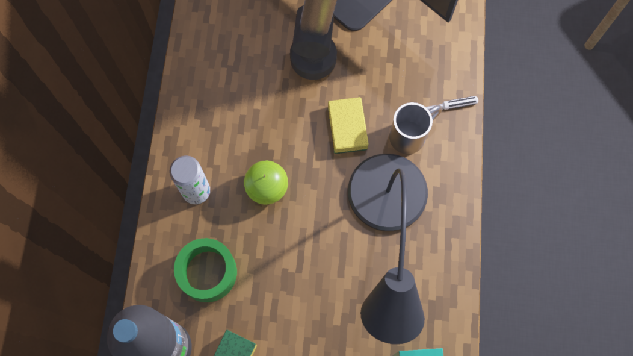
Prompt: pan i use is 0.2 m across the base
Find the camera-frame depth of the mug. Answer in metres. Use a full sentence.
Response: The camera is separated from the mug by 1.43 m.

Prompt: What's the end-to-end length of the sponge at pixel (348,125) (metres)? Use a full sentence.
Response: The span of the sponge at pixel (348,125) along its longest direction is 0.1 m.

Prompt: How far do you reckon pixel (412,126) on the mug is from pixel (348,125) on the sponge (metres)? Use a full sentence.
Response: In the real scene, pixel (412,126) on the mug and pixel (348,125) on the sponge are separated by 0.12 m, point to point.

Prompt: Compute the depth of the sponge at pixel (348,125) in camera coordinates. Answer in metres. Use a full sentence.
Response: The sponge at pixel (348,125) has a depth from the camera of 1.4 m.

